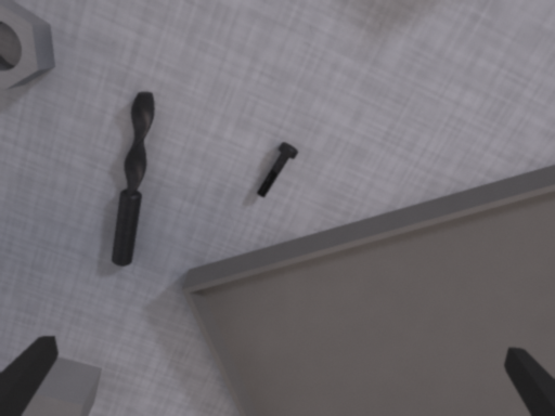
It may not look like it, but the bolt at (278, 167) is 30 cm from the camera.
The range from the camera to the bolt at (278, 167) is 30 cm.
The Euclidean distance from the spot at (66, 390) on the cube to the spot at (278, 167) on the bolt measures 23.2 cm.
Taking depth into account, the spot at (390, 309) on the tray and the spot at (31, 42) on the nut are 29.3 cm apart.
